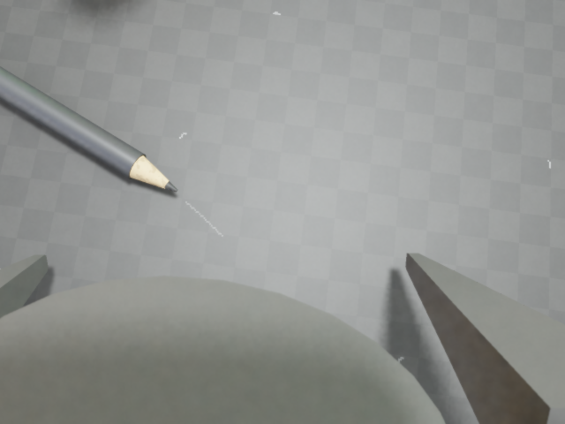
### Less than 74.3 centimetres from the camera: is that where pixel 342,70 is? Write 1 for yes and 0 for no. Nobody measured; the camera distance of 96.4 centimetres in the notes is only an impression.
1

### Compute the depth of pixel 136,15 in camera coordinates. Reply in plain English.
Around 15.7 centimetres.

